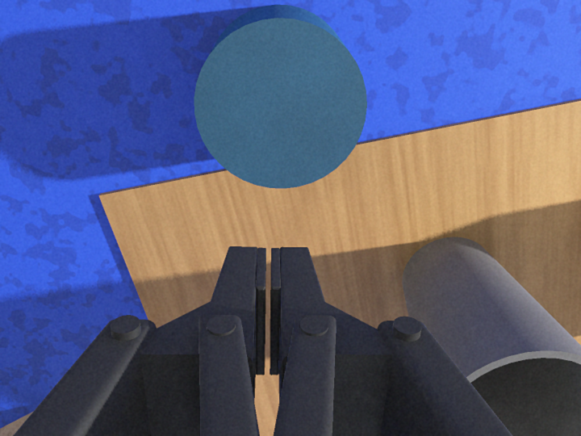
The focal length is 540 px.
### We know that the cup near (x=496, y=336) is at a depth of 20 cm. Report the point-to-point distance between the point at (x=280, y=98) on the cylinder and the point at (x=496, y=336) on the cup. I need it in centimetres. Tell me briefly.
It comes to 12 cm.

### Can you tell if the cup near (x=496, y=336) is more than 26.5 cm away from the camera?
No

